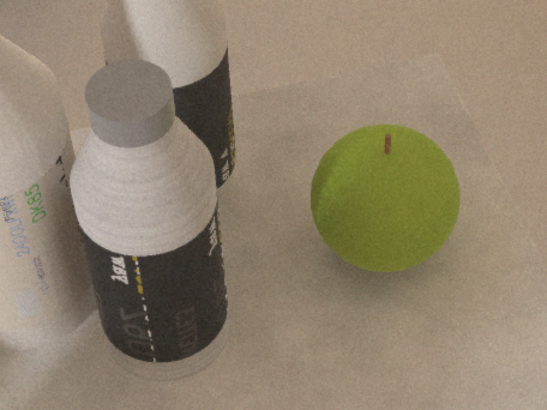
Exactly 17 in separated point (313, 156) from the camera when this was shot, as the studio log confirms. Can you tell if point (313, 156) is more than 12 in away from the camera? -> Yes.
